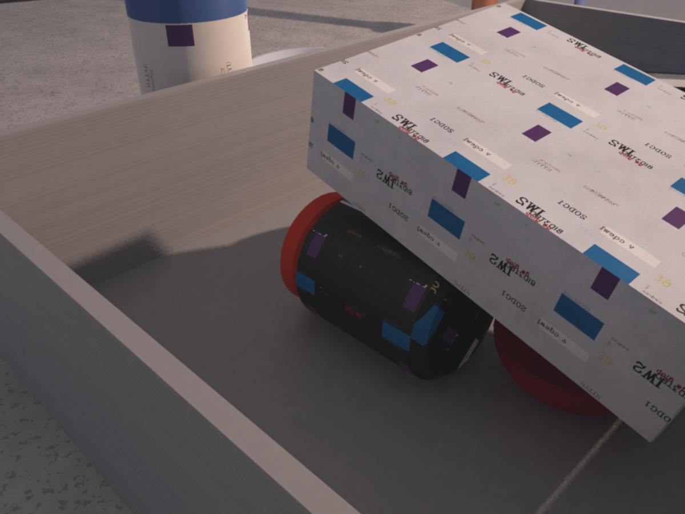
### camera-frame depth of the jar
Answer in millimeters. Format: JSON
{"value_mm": 336}

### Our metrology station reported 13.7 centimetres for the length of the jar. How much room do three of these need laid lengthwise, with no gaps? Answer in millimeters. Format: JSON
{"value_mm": 411}

